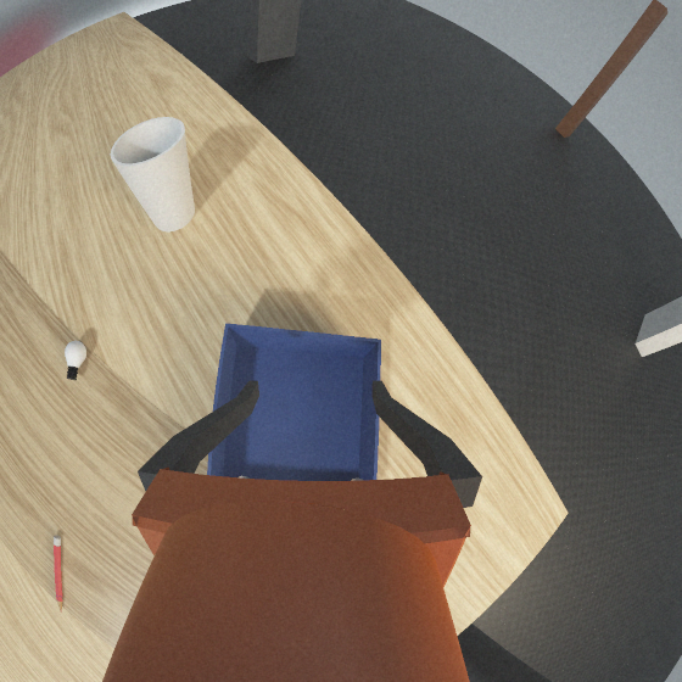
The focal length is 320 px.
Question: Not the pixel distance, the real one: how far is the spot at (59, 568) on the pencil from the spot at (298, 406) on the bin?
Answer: 314 mm

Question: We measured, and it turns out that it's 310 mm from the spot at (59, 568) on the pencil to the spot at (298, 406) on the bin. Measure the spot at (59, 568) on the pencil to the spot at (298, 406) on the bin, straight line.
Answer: 310 mm

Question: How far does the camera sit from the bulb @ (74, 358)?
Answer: 226 mm

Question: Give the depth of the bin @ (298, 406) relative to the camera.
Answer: 268 mm

